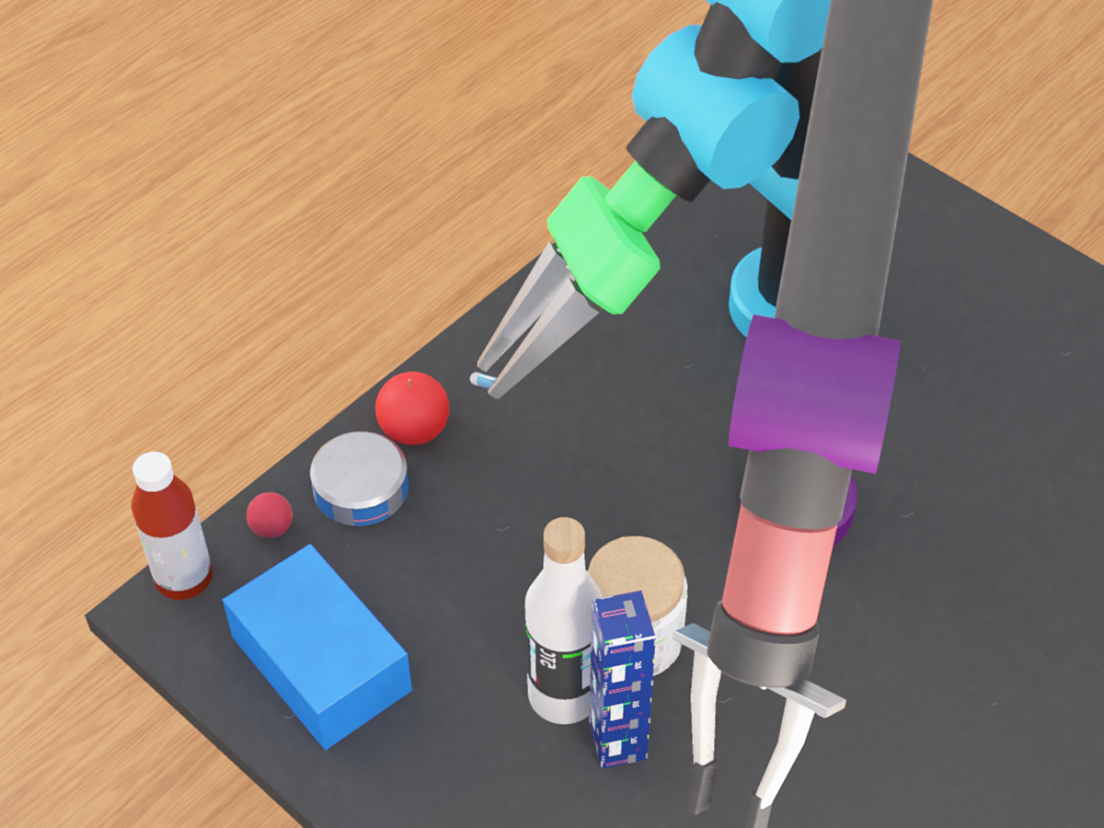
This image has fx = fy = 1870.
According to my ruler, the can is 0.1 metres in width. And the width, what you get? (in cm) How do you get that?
Actual size = 10.0 cm (from the question)
Answer: 10.0 cm
